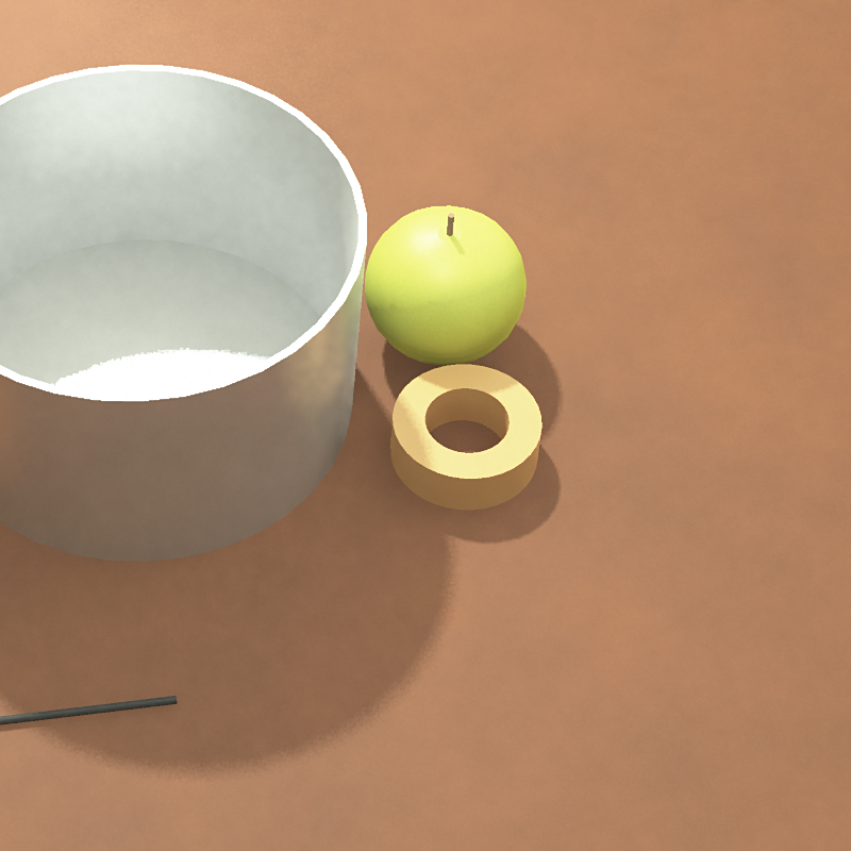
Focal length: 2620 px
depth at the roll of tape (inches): 38.4
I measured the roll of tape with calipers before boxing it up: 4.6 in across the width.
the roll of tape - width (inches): 4.6
